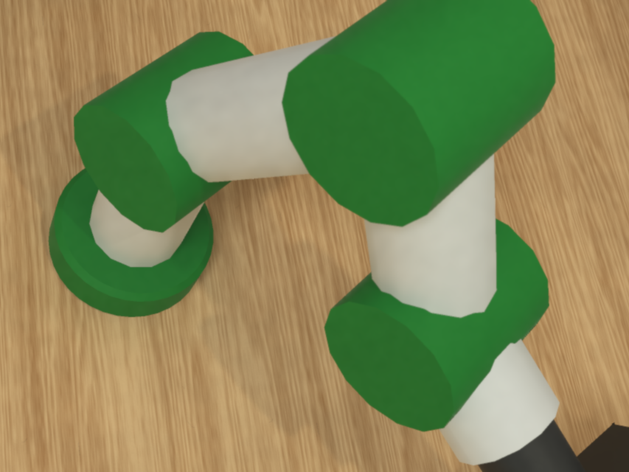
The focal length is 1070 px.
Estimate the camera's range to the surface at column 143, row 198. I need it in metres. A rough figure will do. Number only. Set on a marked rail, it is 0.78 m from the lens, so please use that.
0.78

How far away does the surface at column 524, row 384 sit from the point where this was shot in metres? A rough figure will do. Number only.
0.72

